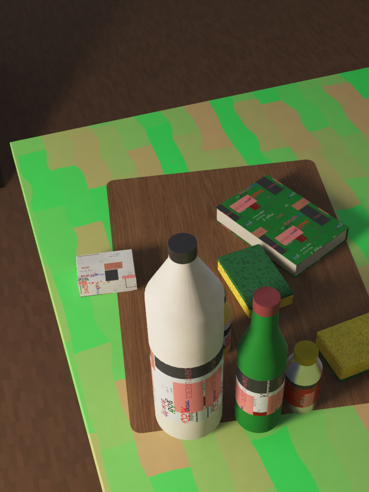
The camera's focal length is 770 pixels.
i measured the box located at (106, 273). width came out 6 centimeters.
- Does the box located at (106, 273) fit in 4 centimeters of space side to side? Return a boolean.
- False
